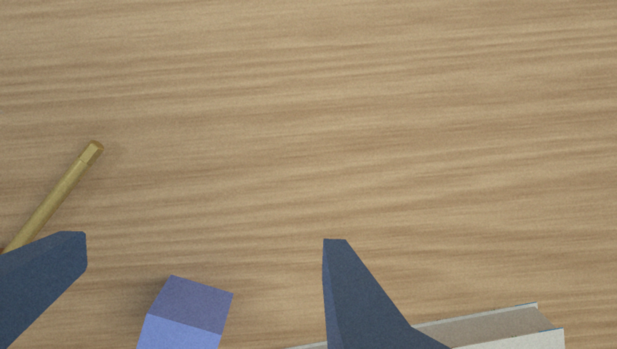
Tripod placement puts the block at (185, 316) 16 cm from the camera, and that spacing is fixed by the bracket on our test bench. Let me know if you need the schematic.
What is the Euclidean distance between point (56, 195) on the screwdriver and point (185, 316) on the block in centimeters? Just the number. 6.4
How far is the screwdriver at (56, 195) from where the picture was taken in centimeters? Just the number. 16.4
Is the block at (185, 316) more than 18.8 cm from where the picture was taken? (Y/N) N
